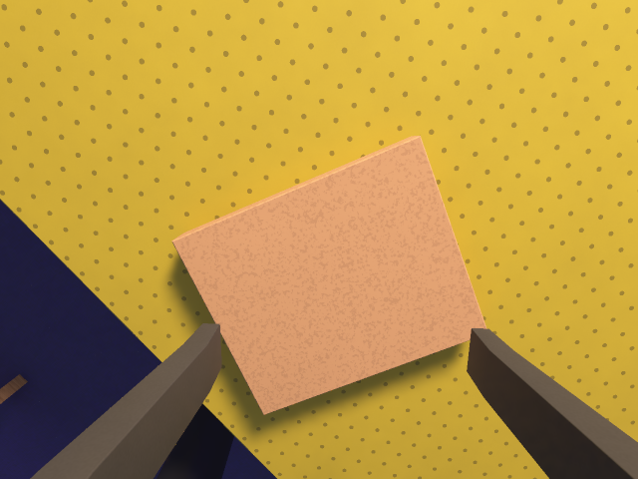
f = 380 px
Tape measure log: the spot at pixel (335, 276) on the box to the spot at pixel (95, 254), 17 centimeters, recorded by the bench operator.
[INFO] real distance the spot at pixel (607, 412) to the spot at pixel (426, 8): 32.4 centimeters.
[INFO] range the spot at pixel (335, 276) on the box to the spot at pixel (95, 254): 17 centimeters.
